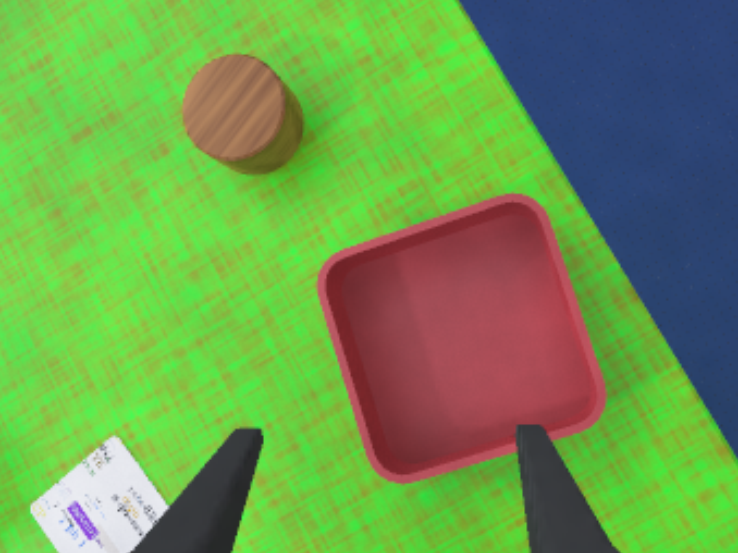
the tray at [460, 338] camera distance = 27.1 cm
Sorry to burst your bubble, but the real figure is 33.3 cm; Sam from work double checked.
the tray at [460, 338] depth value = 33.3 cm
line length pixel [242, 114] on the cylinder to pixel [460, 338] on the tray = 15.8 cm
